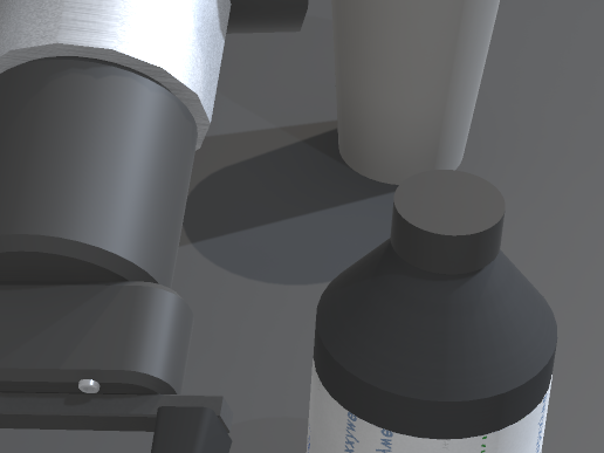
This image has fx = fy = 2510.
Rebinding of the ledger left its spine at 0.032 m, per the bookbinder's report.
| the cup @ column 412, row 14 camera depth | 0.864 m. |
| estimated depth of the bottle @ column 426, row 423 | 0.68 m. |
